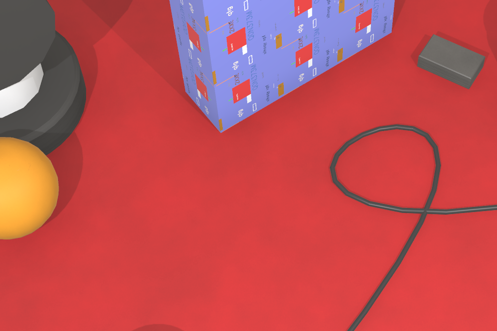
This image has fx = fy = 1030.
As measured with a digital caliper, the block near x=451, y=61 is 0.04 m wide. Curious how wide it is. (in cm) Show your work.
Physical size ~ 4.0 cm (given)
No estimate is needed, so the answer is 4.0 cm.
